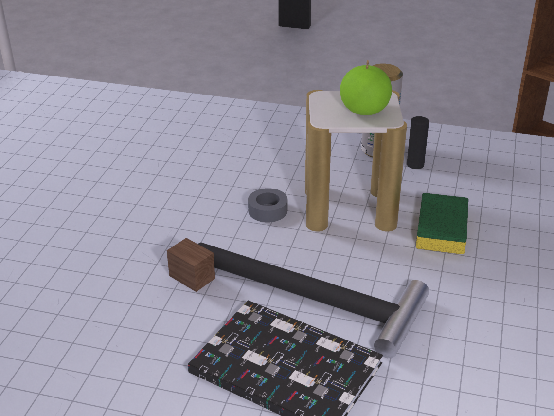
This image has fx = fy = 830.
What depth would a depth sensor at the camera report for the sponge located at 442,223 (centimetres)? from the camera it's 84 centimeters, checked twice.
84
